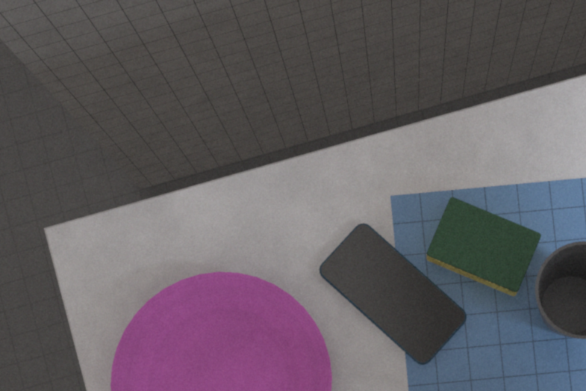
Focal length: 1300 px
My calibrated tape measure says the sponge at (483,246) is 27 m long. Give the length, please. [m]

I think there's been a mix-up: it looks like 0.1 m, not 27 m.

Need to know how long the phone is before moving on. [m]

0.14 m

